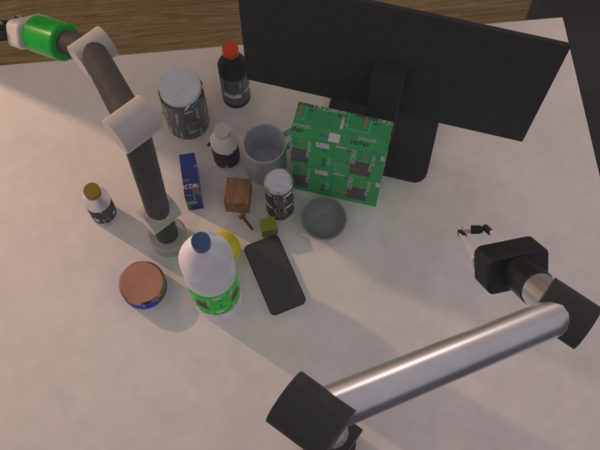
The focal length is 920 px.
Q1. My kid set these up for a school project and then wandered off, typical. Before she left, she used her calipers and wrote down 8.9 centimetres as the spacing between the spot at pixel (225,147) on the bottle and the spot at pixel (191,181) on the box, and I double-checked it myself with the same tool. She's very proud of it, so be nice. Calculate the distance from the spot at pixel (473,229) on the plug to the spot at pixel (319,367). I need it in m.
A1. about 0.409 m

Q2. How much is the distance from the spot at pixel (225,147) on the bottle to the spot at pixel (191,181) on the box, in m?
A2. 0.089 m

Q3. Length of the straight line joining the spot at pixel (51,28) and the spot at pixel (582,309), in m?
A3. about 0.937 m

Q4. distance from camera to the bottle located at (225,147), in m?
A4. about 1.698 m

